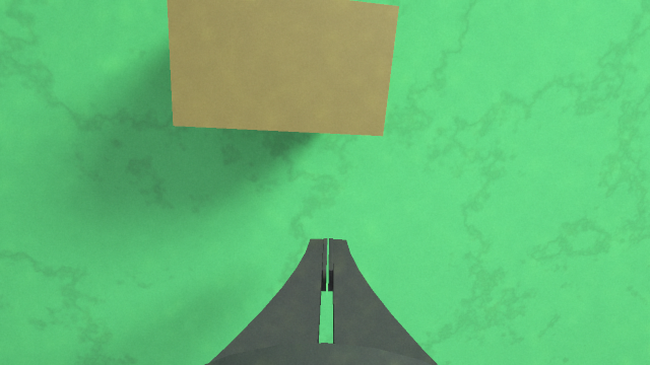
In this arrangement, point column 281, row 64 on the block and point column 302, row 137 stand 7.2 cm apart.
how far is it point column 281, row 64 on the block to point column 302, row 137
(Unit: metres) 0.072 m
